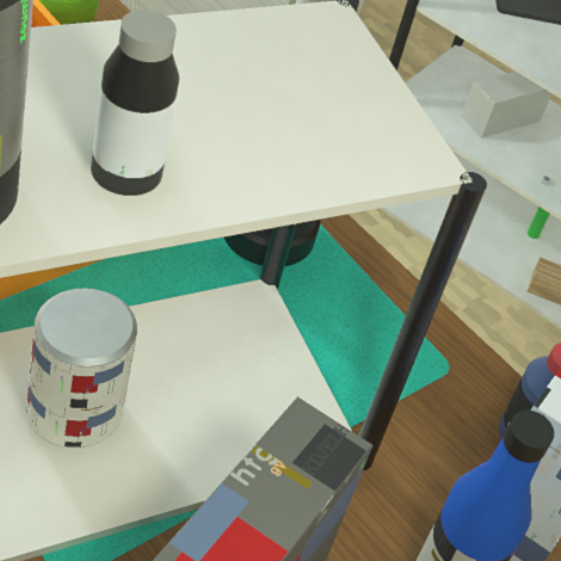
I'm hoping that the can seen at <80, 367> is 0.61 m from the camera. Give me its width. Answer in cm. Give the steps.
Depth ≈ 94.5 cm
Edges: (31, 363), (129, 373)
Size in pixels = √((129 - 31)² + (373 - 363)²) = 99 px
Focal length ≈ 1280 px
Actual size = depth × size in pixels / focal length = 94.5 × 99 / 1280 = 7.3 cm
